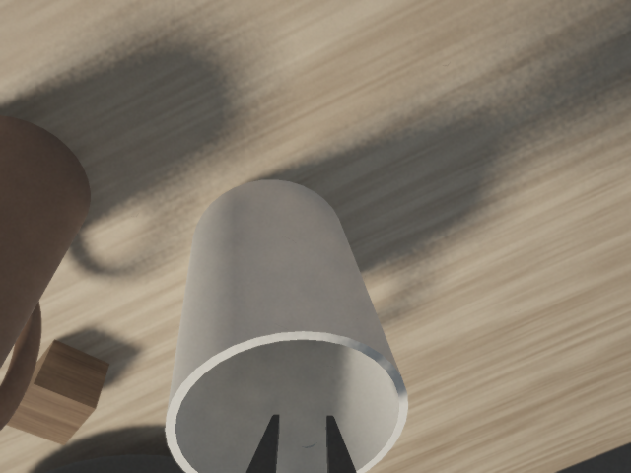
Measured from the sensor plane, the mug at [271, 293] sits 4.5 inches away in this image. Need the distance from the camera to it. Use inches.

That's 4.5 inches.

